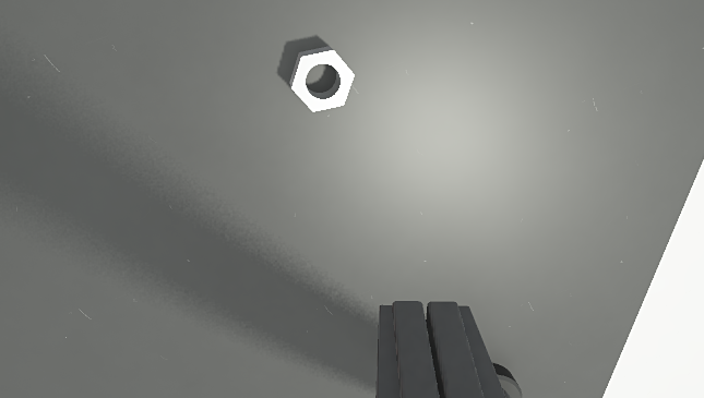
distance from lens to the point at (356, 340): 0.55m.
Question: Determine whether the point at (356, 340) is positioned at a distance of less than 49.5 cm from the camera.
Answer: no

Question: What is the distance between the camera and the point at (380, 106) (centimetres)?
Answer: 44

